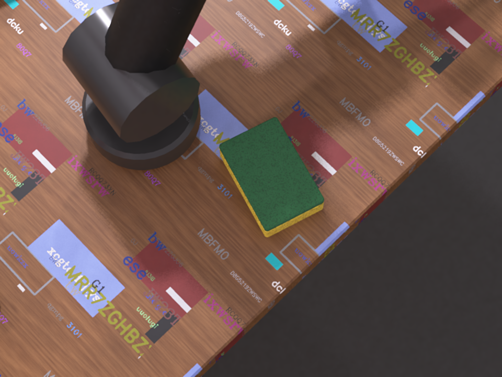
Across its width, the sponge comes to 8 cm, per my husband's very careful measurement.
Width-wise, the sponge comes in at 8 cm.
